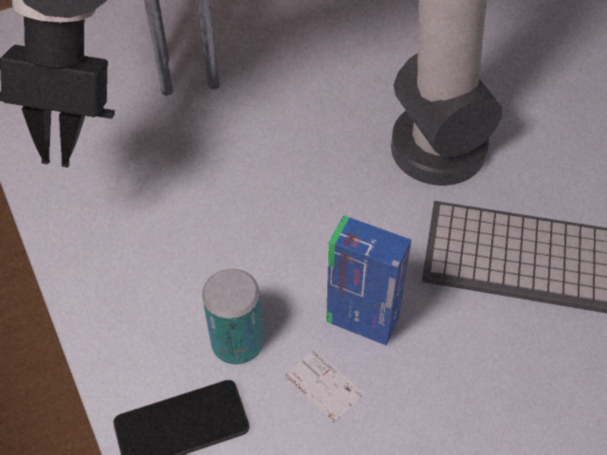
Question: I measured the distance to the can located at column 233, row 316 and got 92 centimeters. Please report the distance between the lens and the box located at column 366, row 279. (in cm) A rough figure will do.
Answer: Depth: 93 centimeters.

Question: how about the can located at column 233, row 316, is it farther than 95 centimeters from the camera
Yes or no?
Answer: no

